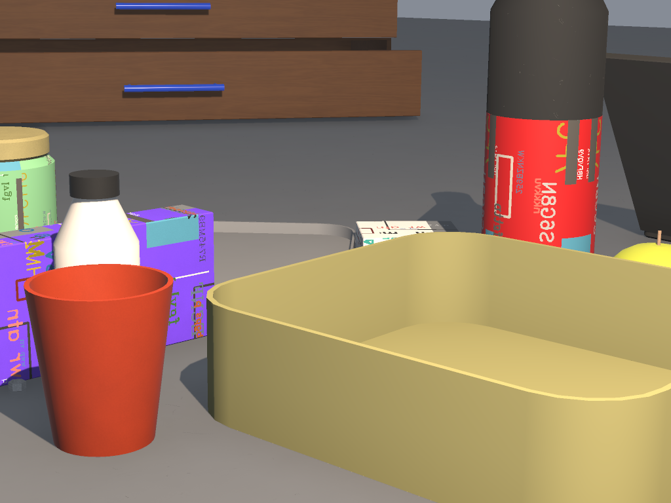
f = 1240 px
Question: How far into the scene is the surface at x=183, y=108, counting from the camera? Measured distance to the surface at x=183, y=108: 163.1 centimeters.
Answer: 163.1 centimeters

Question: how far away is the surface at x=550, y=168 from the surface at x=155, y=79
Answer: 96.1 centimeters

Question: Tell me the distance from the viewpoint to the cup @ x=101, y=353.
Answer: 53.5 centimeters

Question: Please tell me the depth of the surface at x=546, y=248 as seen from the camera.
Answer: 71.2 centimeters

